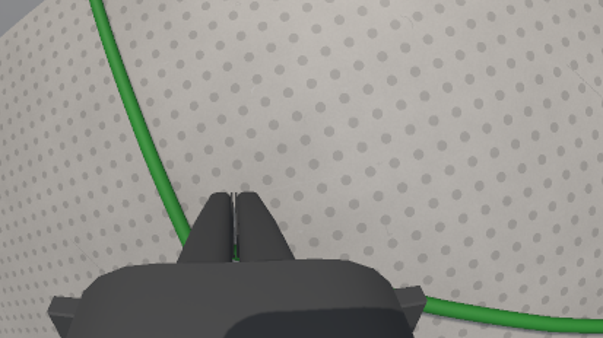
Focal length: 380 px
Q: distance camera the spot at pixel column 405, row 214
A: about 0.12 m
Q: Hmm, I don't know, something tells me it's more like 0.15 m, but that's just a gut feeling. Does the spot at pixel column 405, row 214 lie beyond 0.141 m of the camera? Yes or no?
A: no
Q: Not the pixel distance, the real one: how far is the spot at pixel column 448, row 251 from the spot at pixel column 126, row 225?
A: about 0.119 m
